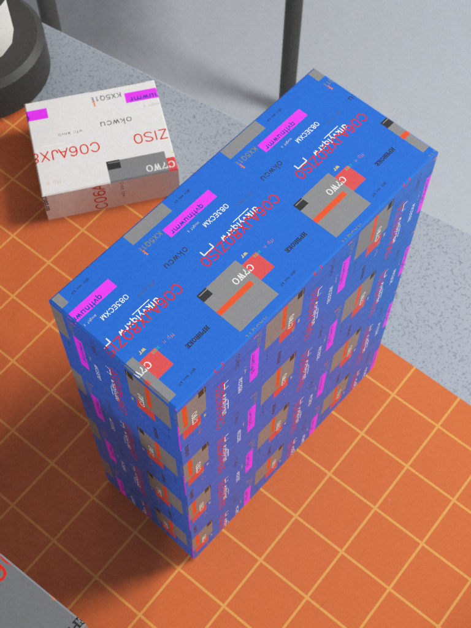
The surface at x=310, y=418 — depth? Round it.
54 cm
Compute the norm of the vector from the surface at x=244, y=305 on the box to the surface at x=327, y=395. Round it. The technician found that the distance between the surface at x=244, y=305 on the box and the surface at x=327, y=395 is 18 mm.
About 18 cm, going by the photo. Is 18 mm a typo?
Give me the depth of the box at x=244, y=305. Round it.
37 cm
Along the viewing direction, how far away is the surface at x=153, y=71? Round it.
182 cm
